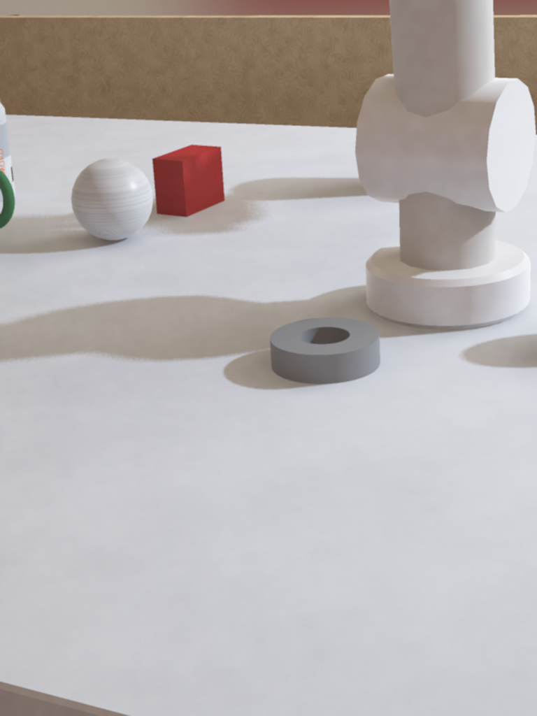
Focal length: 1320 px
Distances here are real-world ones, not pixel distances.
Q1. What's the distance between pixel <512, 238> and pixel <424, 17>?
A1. Roughly 29.5 cm

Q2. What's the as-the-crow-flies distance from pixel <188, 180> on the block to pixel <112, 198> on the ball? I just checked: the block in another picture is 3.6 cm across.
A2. Roughly 11.6 cm

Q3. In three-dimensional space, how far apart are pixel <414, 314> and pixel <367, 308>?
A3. Roughly 5.7 cm

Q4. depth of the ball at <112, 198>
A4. Roughly 109.6 cm

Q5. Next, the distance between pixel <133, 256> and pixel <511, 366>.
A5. Roughly 38.8 cm

